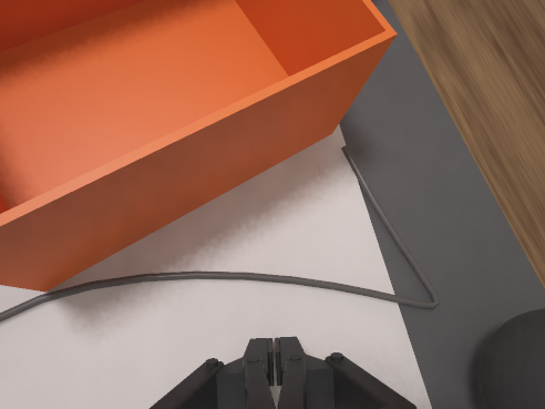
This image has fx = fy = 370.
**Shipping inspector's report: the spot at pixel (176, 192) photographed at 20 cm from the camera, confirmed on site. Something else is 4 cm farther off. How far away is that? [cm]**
24

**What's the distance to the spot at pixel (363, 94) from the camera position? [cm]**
30

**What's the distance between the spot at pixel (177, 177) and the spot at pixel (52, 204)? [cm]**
6

